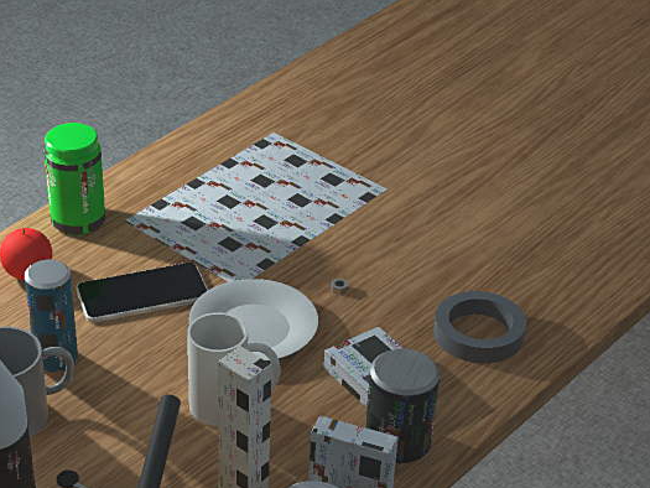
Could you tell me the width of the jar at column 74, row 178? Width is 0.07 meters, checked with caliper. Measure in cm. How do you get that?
True span ≈ 7.0 cm (your figure)
So the width is 7.0 cm.
